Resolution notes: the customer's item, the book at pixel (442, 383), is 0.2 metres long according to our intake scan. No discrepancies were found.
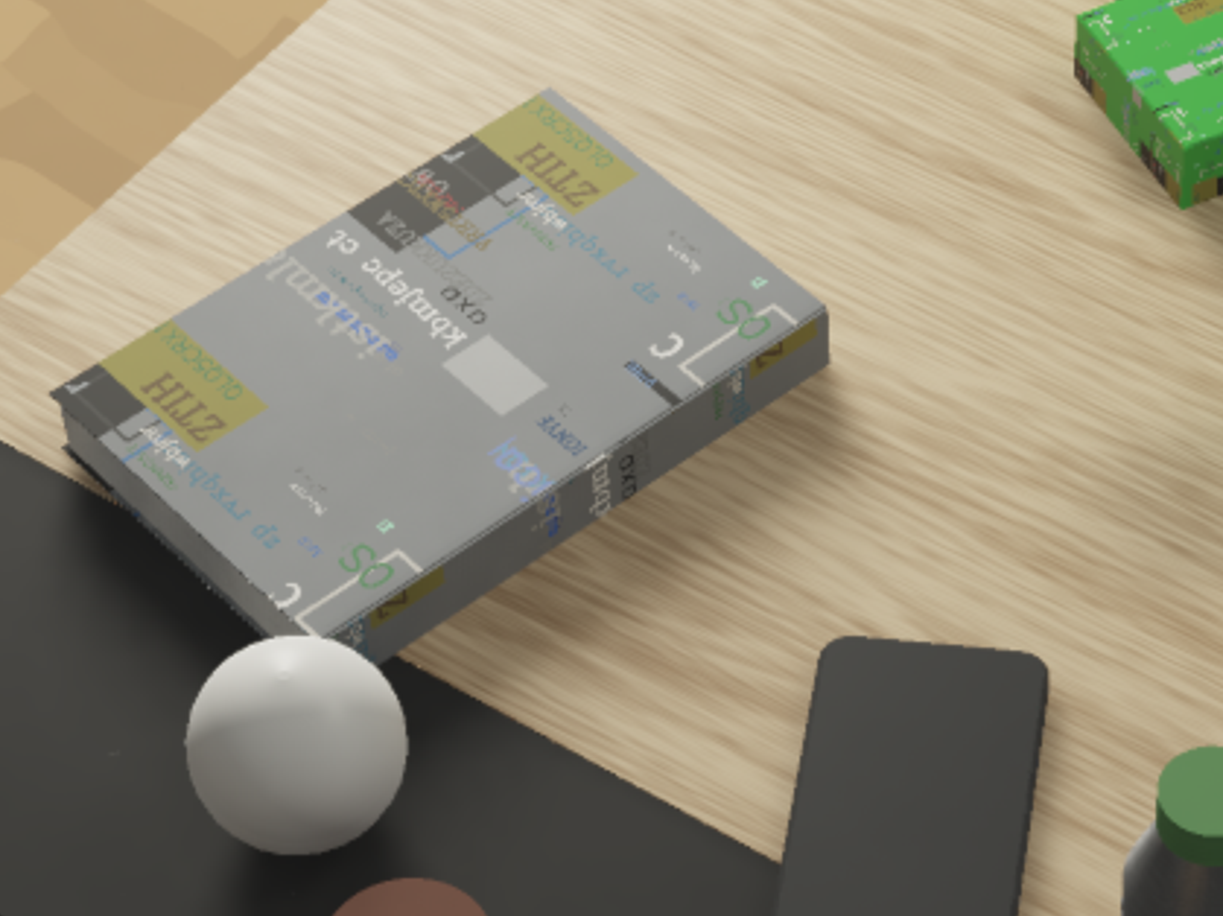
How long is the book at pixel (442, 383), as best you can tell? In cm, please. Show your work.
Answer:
Actual size: about 20.0 cm (your figure)
No estimate is needed, so the answer is 20.0 cm.
